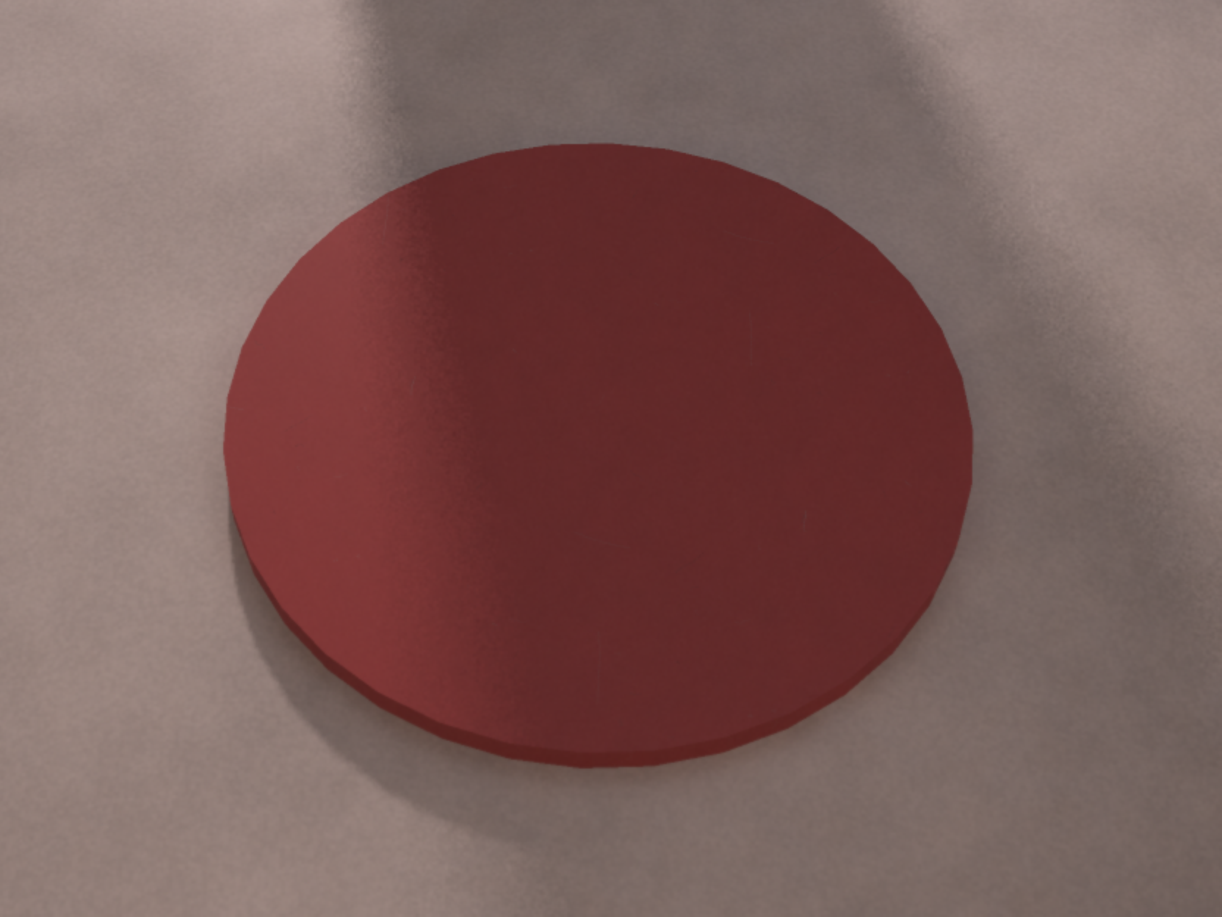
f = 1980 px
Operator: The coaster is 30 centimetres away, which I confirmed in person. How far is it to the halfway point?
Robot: 15 centimetres
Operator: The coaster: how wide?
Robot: 11.3 centimetres
